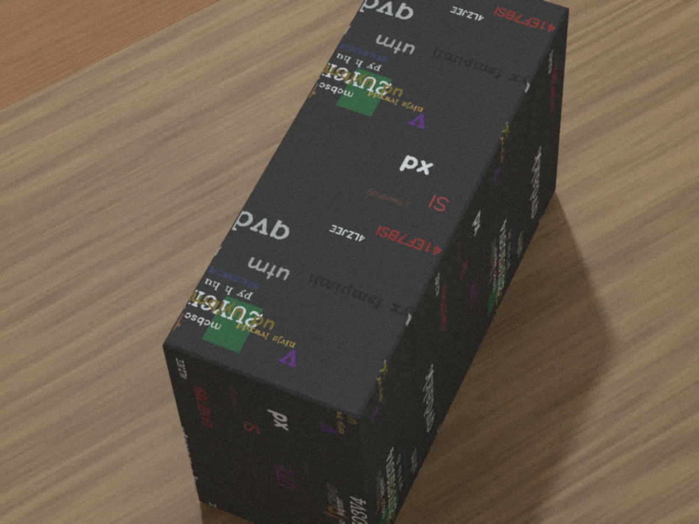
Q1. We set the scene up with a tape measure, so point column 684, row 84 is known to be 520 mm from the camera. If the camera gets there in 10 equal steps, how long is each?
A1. That would be 52 mm.

